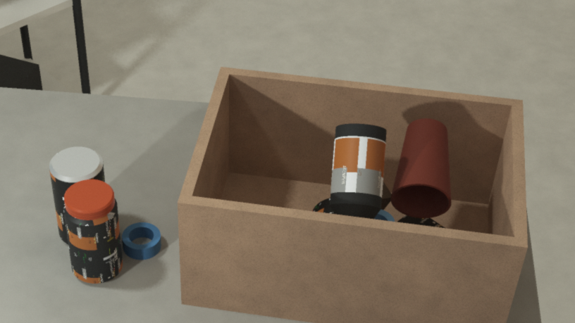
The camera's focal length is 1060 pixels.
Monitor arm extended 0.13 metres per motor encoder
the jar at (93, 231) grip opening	0.06 metres
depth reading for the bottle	1.21 metres
